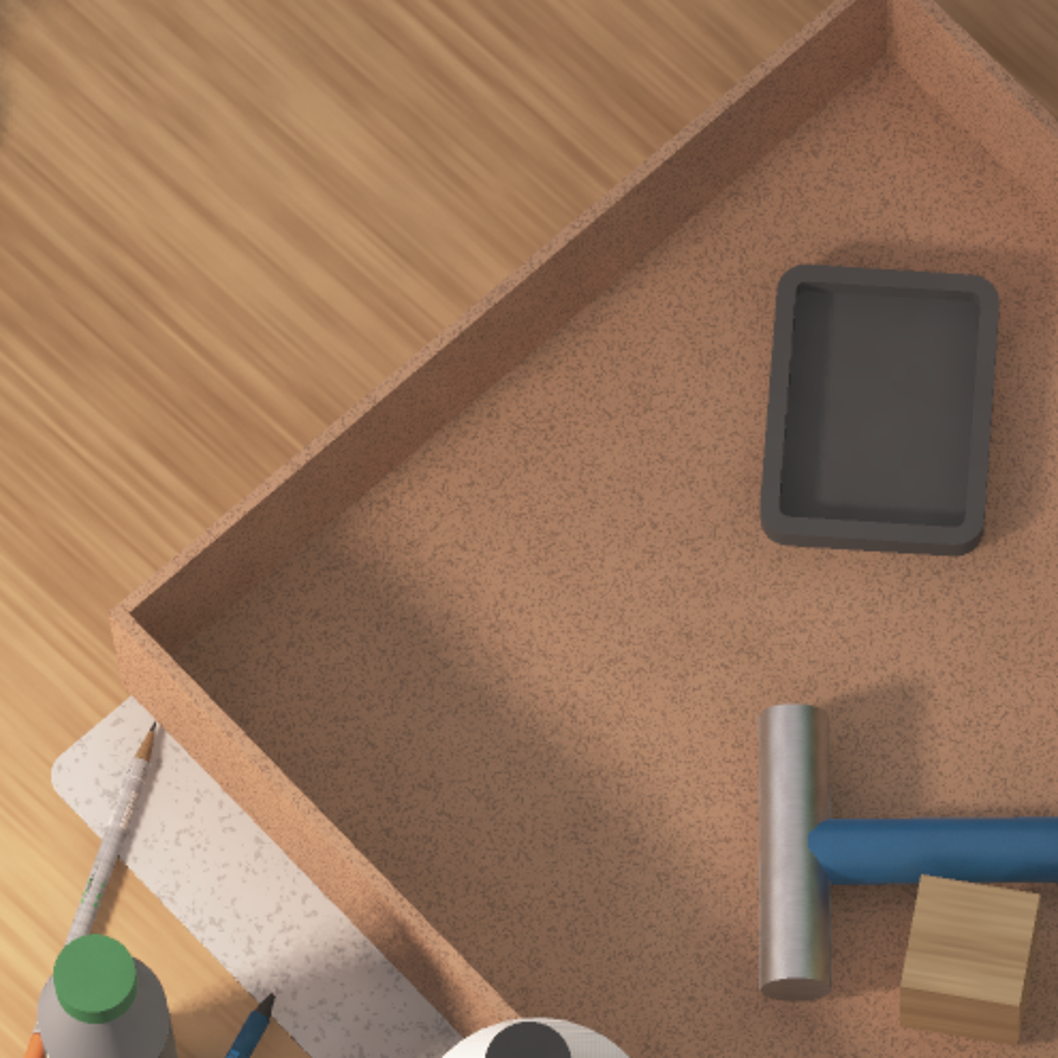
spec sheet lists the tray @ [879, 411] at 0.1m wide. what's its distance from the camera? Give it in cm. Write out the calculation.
True span = 10.0 cm, as given
Edge pixels: (769, 402), (990, 418)
Apparent span = sqrt((990 - 769)^2 + (418 - 402)^2) = 222 px
Focal length ≈ 9880 px
Distance from the camera = focal length * true span / apparent span = 9880 * 10.0 / 222 = 445.0 cm
